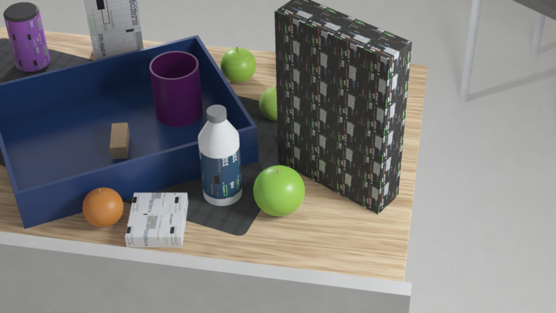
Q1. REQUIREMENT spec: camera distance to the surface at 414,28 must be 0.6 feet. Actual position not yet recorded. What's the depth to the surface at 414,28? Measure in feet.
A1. 10.9 feet.

